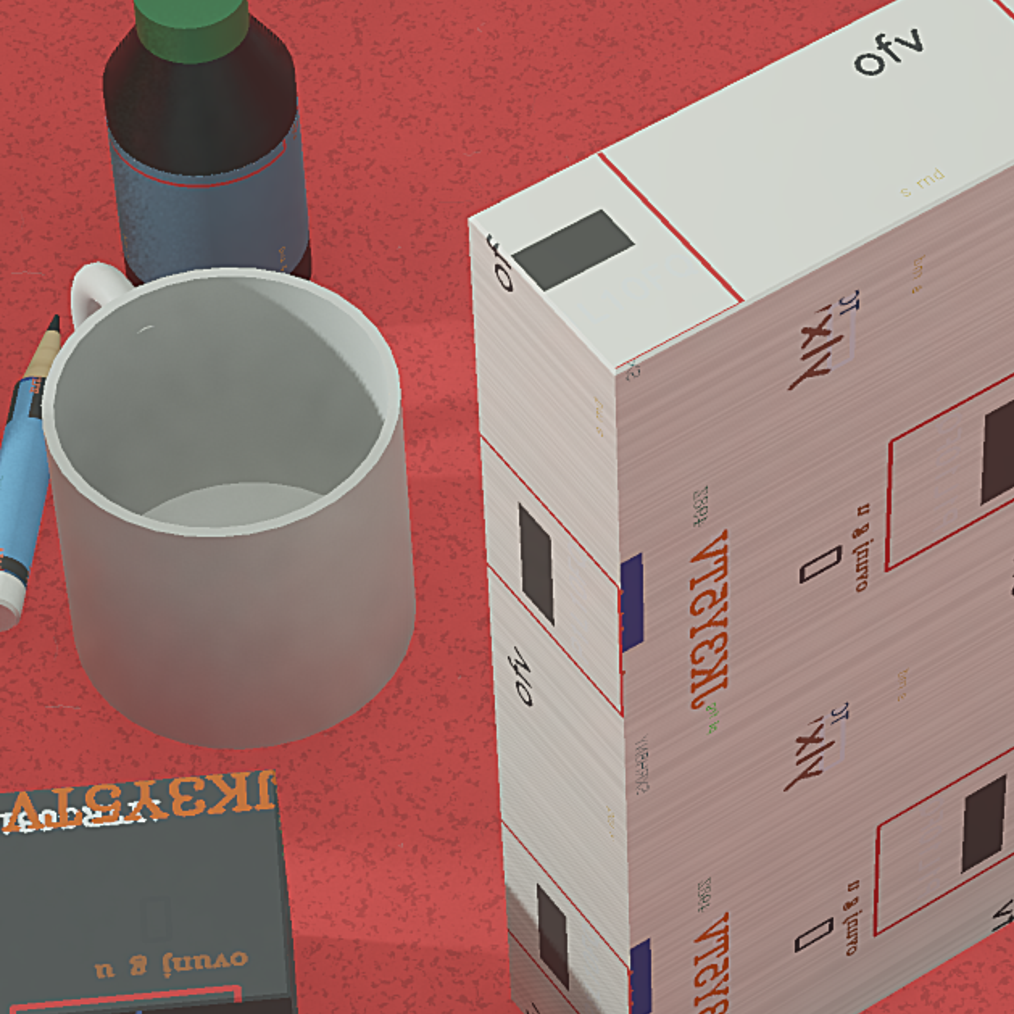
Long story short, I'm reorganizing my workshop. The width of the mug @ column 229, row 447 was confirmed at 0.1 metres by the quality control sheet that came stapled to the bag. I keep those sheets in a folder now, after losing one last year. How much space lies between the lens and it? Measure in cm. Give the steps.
Physical size = 10.0 cm (your figure)
Edge pixels: (57, 514), (407, 489)
Size in the image = √((407 − 57)² + (514 − 489)²) = 351 px
Focal length ≈ 5480 px
Distance from the camera = focal length × physical size / size in the image = 5480 × 10.0 / 351 = 156.1 cm
